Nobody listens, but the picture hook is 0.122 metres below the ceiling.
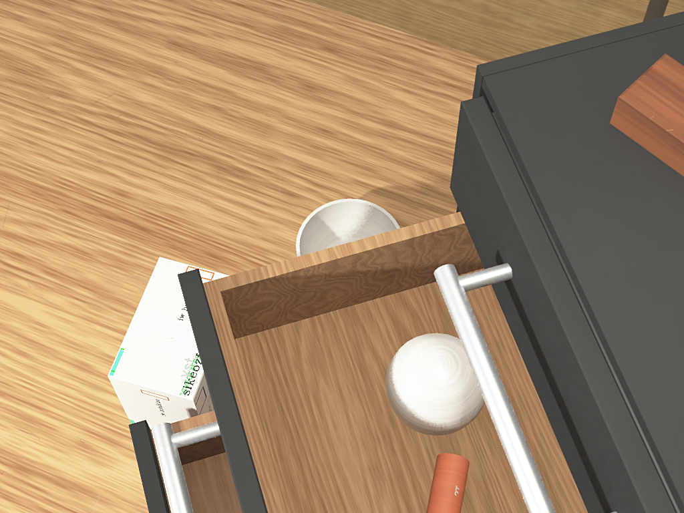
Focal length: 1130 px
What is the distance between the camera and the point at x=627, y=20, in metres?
2.092

